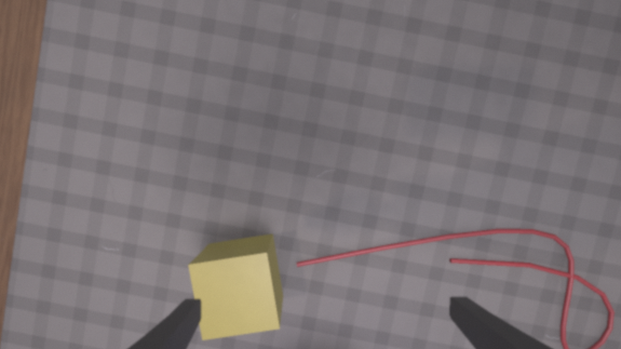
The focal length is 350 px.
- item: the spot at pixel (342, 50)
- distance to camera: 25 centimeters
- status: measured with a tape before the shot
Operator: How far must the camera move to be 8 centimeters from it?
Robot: Going by the figure you gave, it's 17 centimeters.
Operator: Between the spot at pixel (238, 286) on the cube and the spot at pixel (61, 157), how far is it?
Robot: I get 16.6 centimeters.
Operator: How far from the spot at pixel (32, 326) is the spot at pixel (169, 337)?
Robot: I get 24.3 centimeters.
